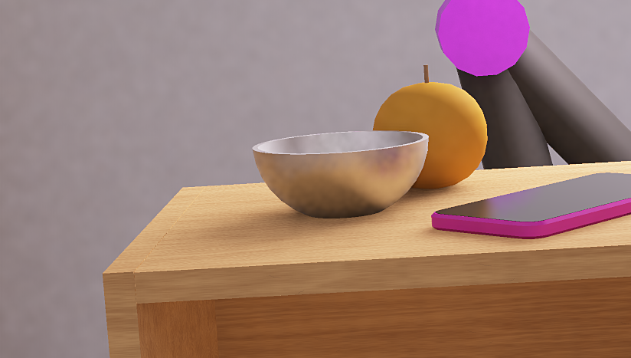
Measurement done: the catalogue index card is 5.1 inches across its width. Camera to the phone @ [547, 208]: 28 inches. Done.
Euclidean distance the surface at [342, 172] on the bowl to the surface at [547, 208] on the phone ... 3.9 inches.
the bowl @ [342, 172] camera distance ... 29.2 inches.
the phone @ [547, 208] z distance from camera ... 28 inches.
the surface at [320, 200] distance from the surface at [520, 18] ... 22.2 inches.
